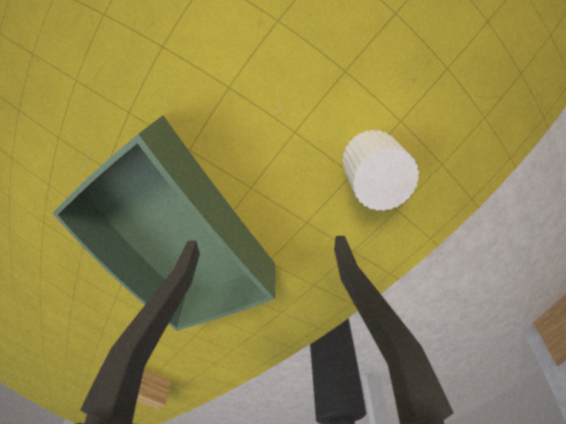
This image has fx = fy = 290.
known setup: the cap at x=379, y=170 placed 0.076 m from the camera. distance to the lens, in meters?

0.076 m

